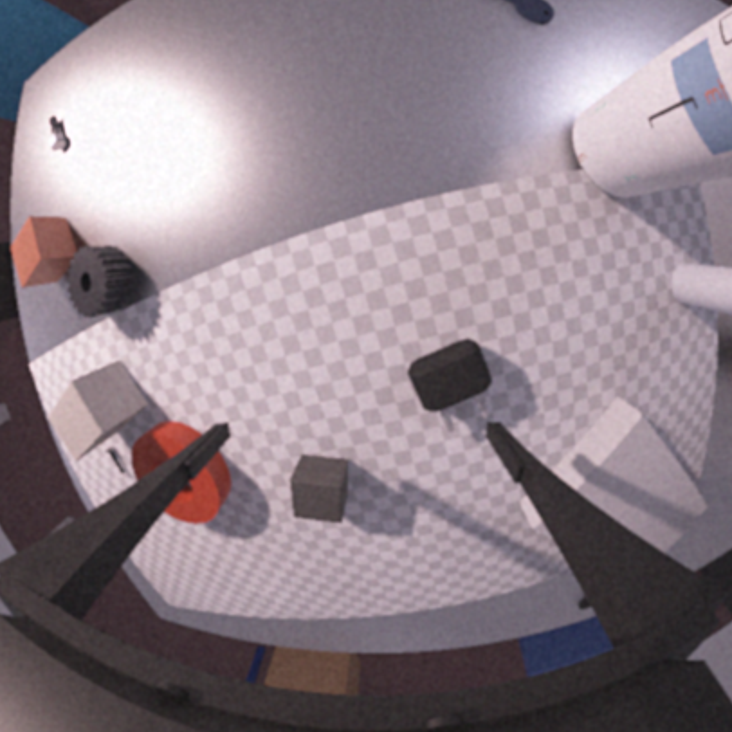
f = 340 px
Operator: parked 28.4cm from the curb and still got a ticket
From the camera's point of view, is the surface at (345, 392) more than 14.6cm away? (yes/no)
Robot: Yes
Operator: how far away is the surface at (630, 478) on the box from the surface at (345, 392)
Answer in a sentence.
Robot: The direct distance between the surface at (630, 478) on the box and the surface at (345, 392) works out to 17.2cm.
